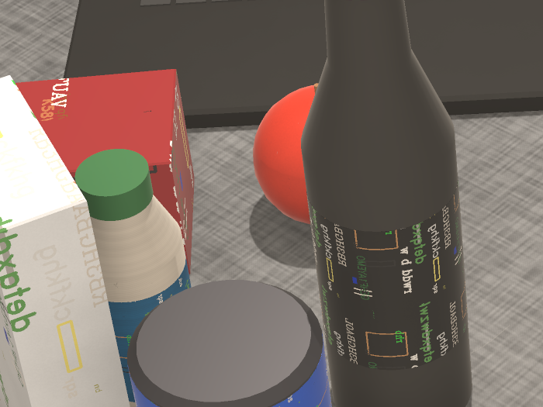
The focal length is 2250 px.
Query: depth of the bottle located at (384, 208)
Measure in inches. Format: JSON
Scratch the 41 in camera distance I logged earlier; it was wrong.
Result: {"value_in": 33.9}
